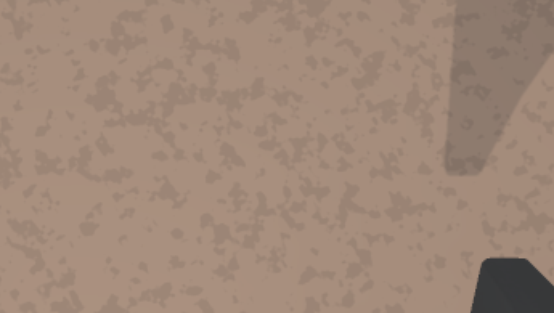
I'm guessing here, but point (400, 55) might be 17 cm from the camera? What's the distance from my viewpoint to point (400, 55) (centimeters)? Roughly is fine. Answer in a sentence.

I'd say 15 cm.

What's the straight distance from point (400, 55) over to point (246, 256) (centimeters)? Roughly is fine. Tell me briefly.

Straight line: 4 cm.

